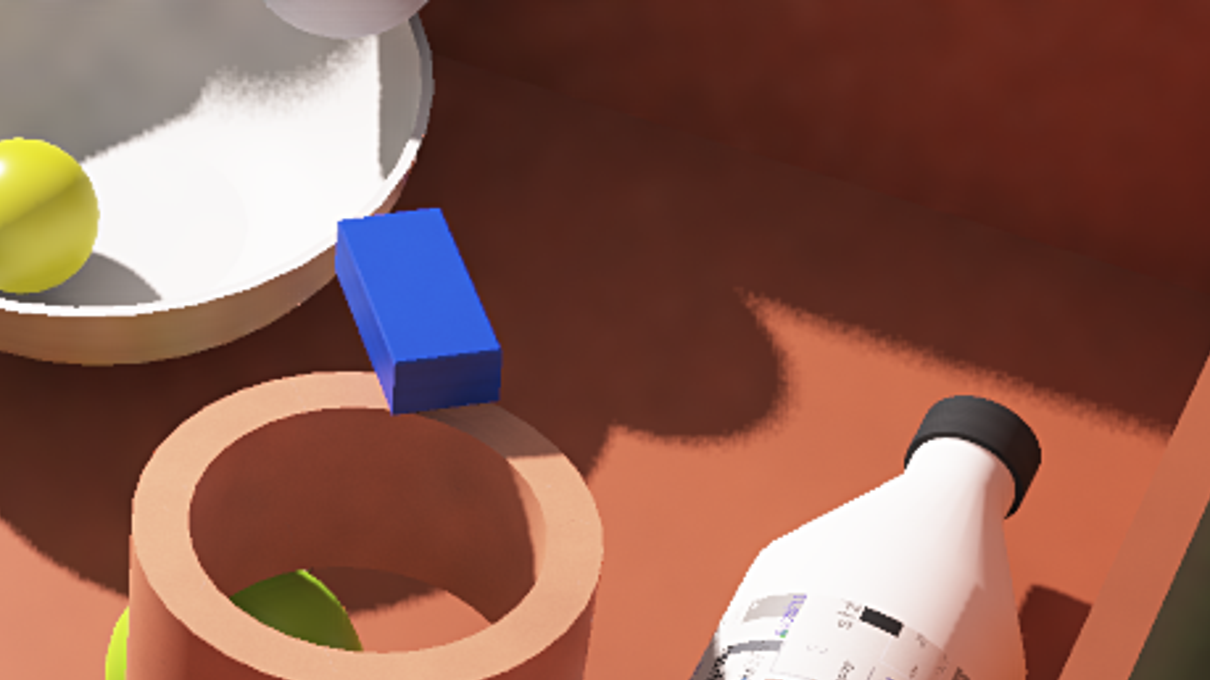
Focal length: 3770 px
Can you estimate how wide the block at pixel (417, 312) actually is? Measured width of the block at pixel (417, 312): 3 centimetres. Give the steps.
Physical span ~ 3.0 cm (your figure)
Answer: 3.0 cm
